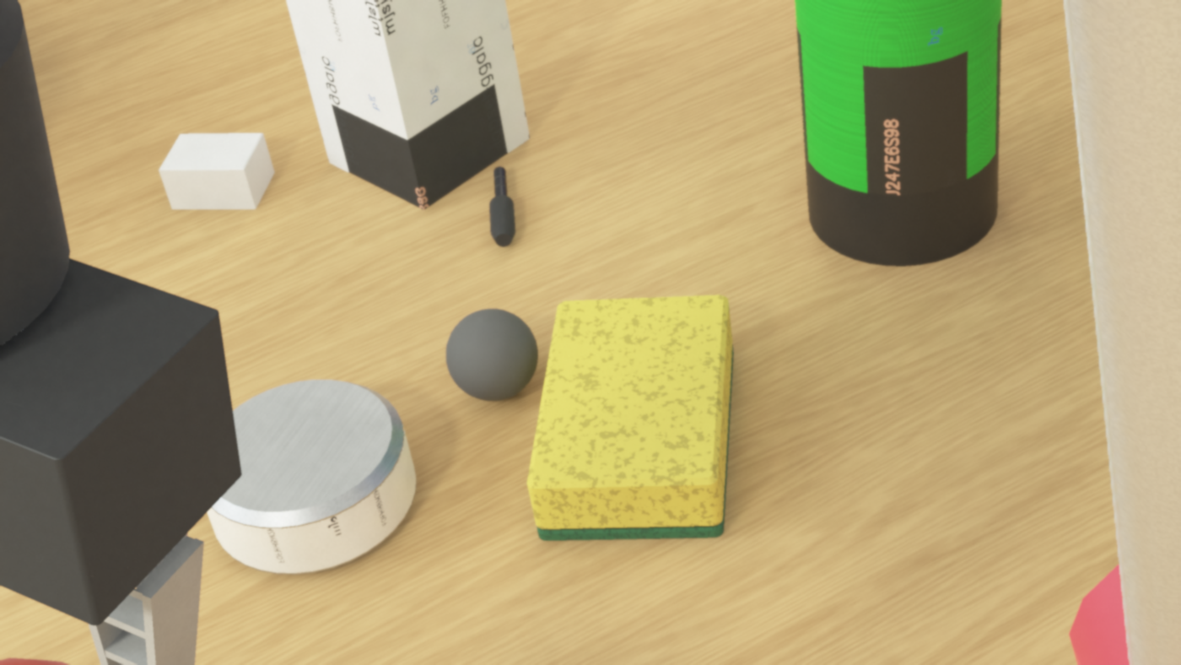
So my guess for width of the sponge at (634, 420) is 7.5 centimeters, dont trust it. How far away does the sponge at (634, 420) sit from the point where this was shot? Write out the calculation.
True size ≈ 7.6 cm
Opposite edges: (538, 418), (730, 418)
Apparent size = 730 - 538 = 192 px
Focal length ≈ 1810 px
Depth = focal length · true size / apparent size = 1810 · 7.6 / 192 = 71.6 cm
